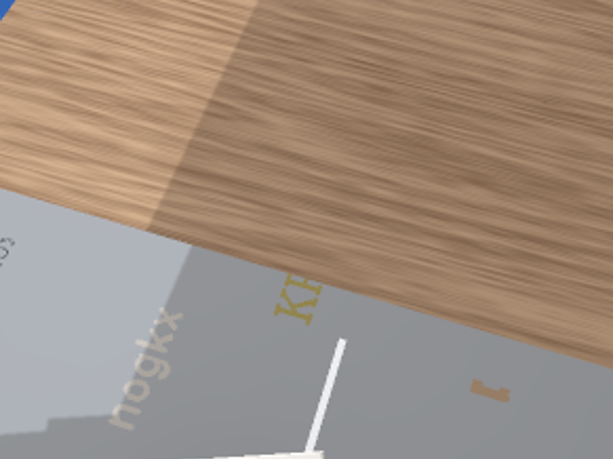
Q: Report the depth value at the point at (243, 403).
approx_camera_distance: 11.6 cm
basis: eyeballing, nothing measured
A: 14.9 cm
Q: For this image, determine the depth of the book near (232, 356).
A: 15.5 cm
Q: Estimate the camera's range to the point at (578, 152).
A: 21.3 cm
